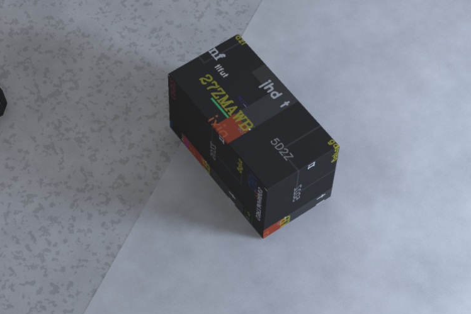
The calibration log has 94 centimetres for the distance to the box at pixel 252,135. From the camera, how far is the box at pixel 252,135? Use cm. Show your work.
Depth = 94.0 cm (as stated)
There's nothing to calculate: the depth is 94.0 cm.
